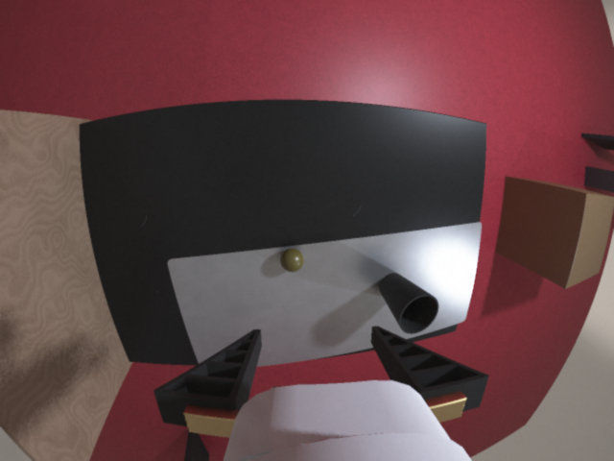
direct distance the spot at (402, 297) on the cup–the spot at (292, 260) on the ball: 7.5 in
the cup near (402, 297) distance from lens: 16.7 in
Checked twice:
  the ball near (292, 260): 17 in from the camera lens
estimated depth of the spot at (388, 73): 49.1 in
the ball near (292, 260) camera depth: 17 in
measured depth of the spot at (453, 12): 46.3 in
